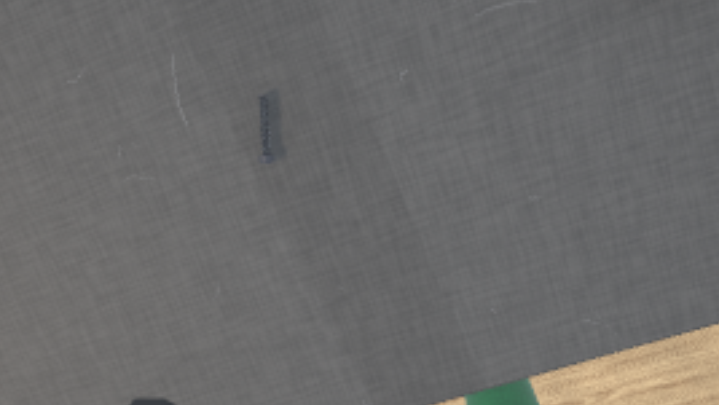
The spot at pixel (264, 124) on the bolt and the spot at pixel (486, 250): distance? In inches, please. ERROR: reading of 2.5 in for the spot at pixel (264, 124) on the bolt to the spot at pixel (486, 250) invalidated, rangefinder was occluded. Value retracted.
Roughly 4.8 in.
